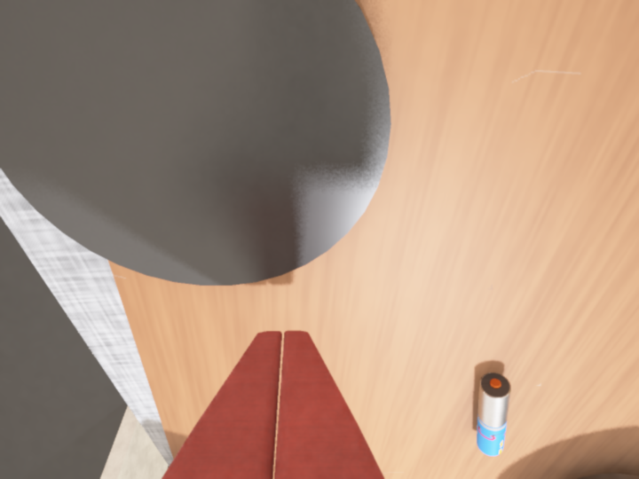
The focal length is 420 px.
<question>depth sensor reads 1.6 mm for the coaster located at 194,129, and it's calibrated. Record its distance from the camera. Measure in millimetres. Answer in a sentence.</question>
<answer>About 90 mm, going by the photo. Is 1.6 mm a typo?</answer>
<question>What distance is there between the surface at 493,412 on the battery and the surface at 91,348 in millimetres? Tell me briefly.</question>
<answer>Close to 144 mm.</answer>
